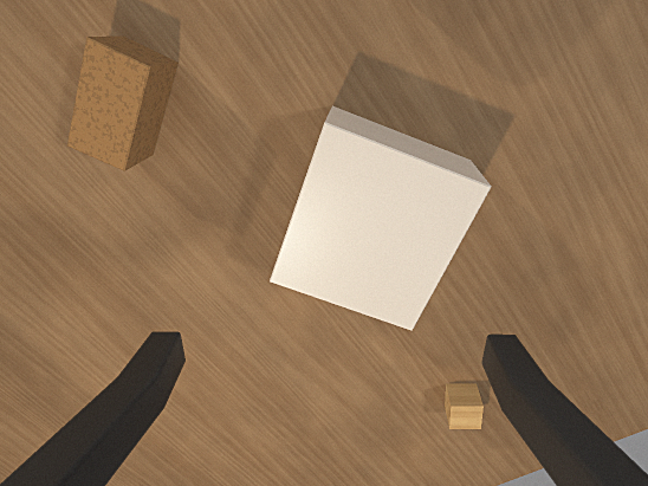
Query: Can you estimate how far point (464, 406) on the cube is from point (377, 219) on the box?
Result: 7.2 in.
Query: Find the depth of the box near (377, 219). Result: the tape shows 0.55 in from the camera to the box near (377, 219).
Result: I think there's been a mix-up: it looks like 9.6 in, not 0.55 in.
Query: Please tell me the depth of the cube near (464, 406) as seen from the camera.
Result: 13.2 in.
